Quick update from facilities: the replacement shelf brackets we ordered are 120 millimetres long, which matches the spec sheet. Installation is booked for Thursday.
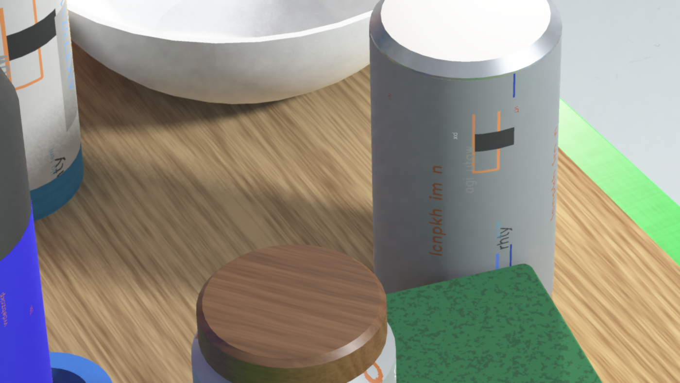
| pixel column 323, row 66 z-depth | 1029 millimetres |
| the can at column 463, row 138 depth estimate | 900 millimetres |
